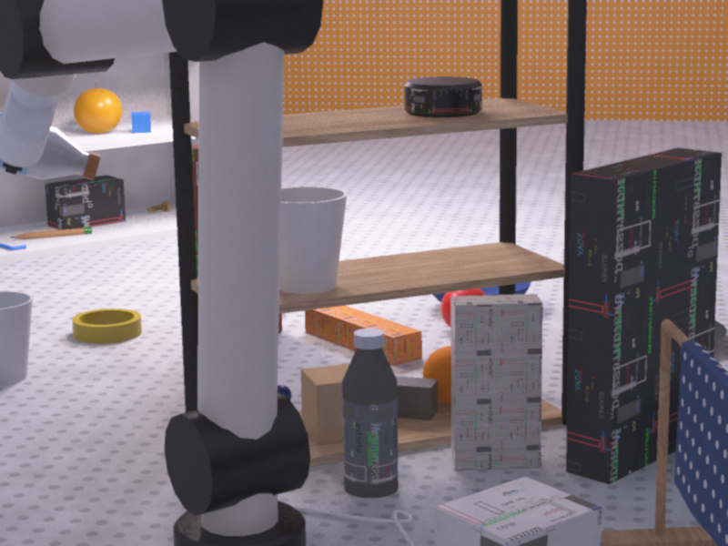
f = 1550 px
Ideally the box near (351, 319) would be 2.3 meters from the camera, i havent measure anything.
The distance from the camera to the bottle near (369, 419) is 1.53 meters.
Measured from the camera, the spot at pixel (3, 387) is 1.92 meters away.
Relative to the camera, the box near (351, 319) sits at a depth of 2.06 meters.
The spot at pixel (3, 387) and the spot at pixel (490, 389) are 0.66 meters apart.
